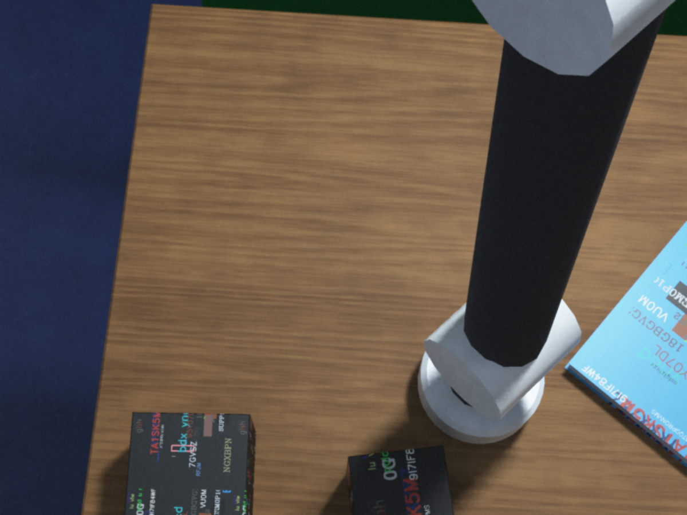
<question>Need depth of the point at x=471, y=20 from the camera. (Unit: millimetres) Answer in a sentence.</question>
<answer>The point at x=471, y=20 is at a depth of 1255 mm.</answer>
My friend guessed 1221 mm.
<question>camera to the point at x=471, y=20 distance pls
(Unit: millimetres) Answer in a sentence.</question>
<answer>The distance from the camera to the point at x=471, y=20 is 1255 mm.</answer>
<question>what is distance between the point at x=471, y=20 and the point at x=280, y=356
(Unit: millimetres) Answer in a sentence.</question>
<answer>Measured in 3D, the distance from the point at x=471, y=20 to the point at x=280, y=356 is 596 mm.</answer>
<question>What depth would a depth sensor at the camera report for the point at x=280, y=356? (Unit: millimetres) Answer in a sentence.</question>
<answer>Relative to the camera, the point at x=280, y=356 sits at a depth of 809 mm.</answer>
